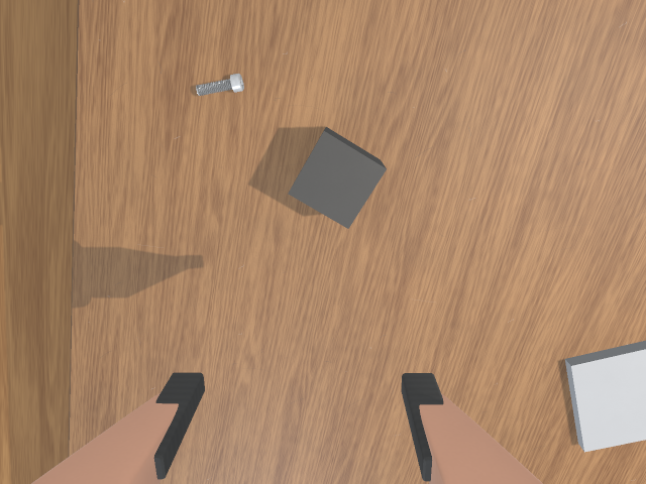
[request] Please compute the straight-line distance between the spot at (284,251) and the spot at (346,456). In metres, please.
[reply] Around 0.166 metres, point to point.
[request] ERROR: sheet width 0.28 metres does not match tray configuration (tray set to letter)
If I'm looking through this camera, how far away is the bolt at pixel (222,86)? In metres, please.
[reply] Somewhere near 0.239 metres.
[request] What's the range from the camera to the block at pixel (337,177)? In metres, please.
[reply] Roughly 0.223 metres from the viewpoint.
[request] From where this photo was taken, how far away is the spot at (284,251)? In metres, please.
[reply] Depth: 0.276 metres.
